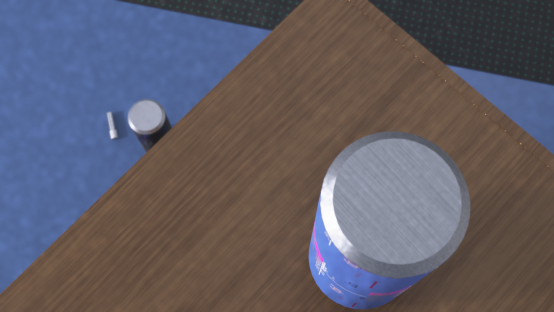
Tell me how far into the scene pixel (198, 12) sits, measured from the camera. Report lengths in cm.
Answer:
230.9 cm.
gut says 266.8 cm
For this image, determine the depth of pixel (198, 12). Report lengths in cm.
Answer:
Roughly 230.9 cm from the viewpoint.
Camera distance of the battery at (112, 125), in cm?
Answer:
It's roughly 120.9 cm from the lens.
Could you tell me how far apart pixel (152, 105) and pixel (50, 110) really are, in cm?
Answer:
It's about 23.5 cm.
